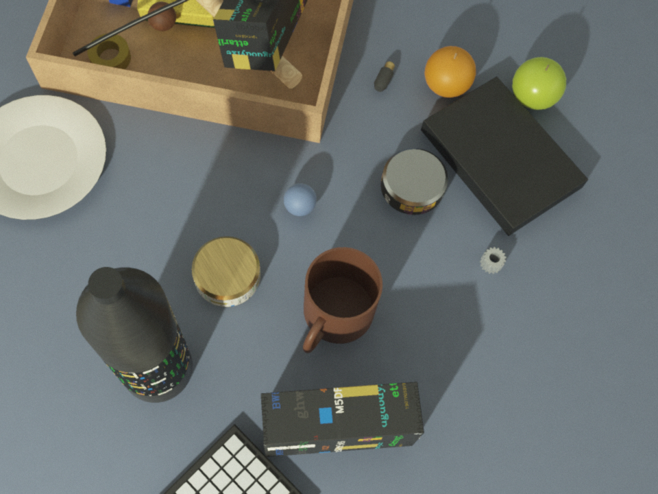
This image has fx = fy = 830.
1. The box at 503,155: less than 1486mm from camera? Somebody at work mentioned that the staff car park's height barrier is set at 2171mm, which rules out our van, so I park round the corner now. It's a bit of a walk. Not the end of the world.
Yes
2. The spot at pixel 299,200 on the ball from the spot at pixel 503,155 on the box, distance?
280mm
